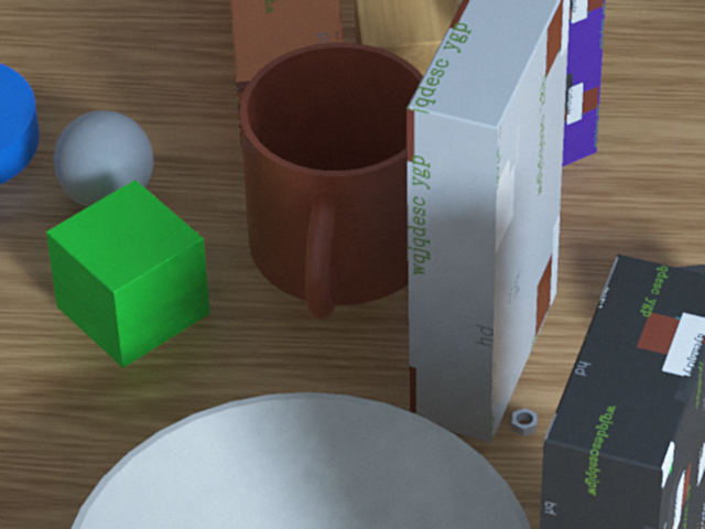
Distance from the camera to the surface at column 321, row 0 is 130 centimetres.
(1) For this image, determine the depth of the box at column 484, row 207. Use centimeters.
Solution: The camera is 106.5 centimetres from the box at column 484, row 207.
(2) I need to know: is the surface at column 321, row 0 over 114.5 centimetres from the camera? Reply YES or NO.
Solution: YES
